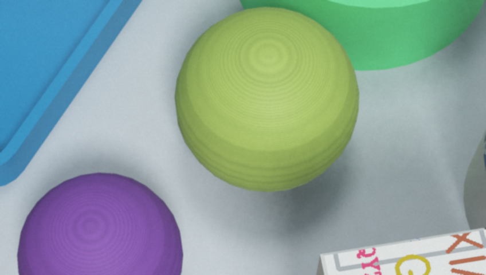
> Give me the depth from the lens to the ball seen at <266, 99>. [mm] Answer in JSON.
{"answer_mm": 370}
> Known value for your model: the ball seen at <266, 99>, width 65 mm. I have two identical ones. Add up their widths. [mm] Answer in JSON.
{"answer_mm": 130}
